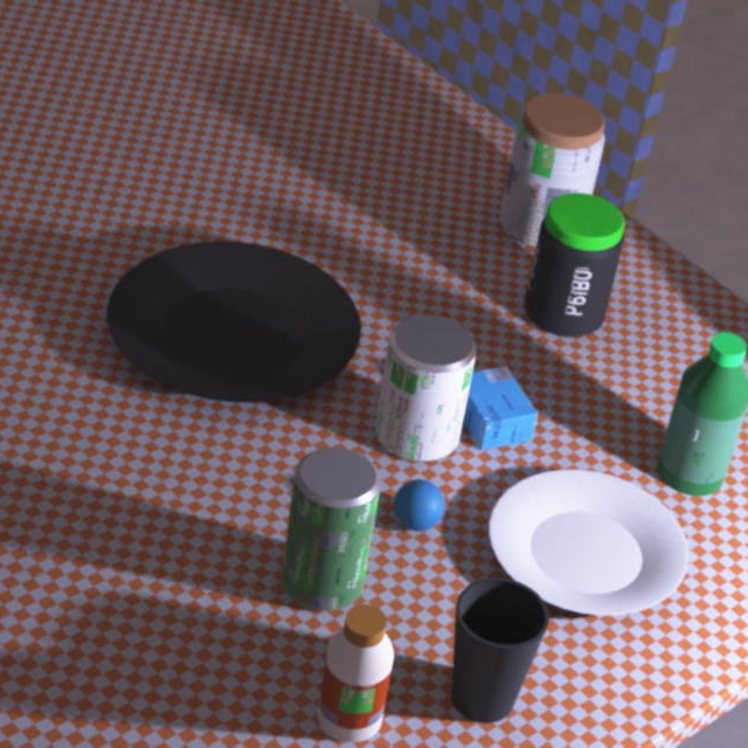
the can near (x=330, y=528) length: 13 cm
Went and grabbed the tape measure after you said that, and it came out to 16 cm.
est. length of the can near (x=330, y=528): 16 cm
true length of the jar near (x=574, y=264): 16 cm
